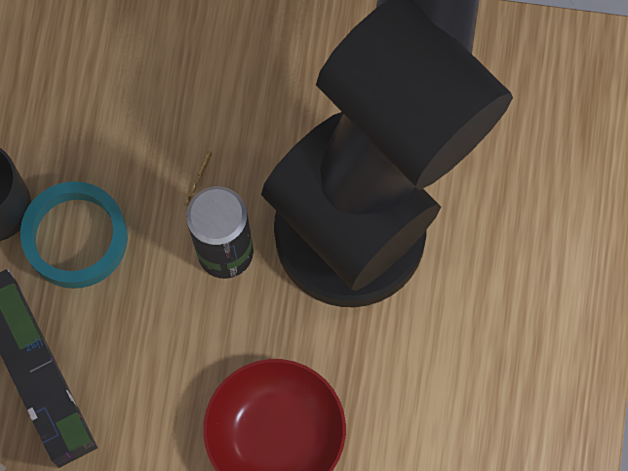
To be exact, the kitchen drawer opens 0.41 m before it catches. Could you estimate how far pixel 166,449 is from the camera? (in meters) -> About 1.7 m
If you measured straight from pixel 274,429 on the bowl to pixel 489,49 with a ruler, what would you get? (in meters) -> About 0.42 m
